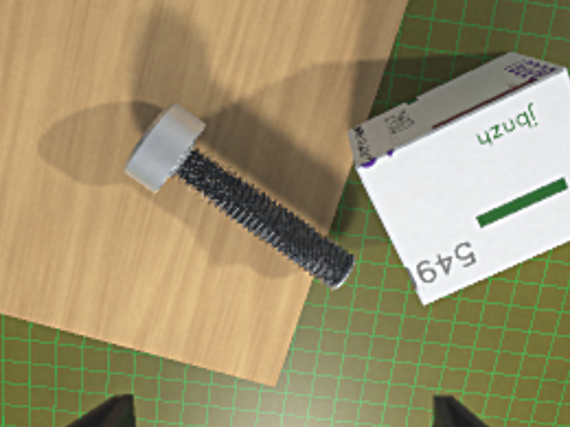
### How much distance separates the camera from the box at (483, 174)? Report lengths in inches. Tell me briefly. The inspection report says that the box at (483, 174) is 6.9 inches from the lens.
6.9 inches, as you mentioned.

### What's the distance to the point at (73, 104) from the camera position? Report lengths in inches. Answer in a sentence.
It's 8.9 inches away.

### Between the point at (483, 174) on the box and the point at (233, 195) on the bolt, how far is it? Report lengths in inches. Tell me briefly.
Straight line: 3.3 inches.

